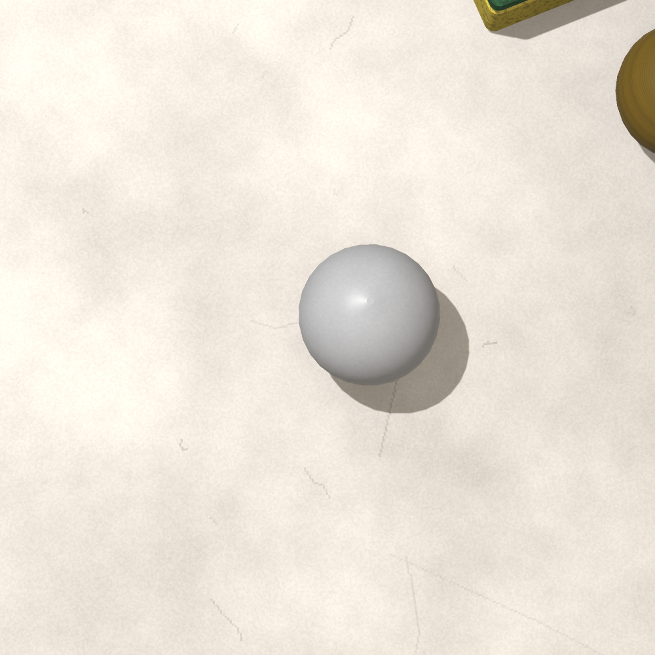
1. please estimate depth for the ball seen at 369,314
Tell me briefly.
About 52.9 centimetres.
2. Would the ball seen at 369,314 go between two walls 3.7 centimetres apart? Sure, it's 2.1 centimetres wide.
yes
